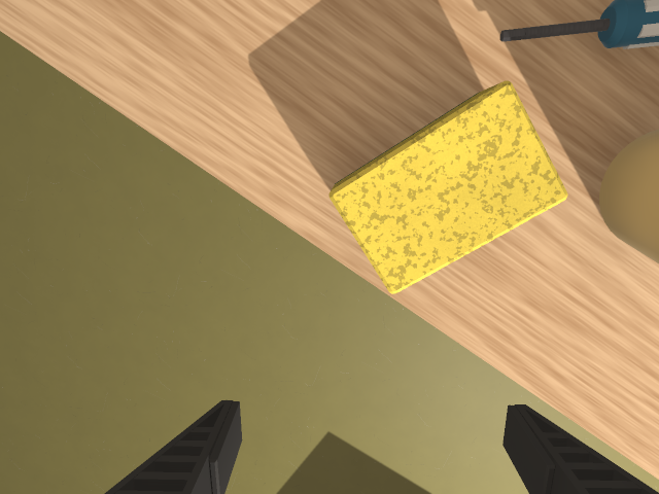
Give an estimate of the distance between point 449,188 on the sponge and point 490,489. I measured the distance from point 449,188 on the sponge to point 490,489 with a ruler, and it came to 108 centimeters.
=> 108 centimeters
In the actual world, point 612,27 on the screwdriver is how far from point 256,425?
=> 102.1 centimeters
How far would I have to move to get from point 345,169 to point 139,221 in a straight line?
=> 78.5 centimeters
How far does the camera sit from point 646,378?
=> 23.4 centimeters
